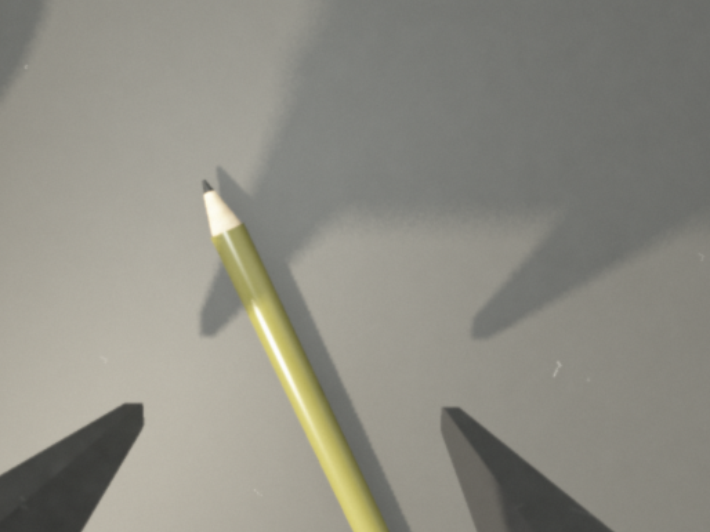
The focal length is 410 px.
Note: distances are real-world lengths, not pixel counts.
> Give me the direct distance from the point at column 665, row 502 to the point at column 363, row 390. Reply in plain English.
It's about 3.7 inches.
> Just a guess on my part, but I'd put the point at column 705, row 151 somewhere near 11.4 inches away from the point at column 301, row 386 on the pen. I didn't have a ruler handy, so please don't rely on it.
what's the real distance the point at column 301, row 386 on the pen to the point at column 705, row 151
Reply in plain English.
Approximately 4.6 inches.
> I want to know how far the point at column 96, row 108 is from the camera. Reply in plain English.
3.8 inches or so.
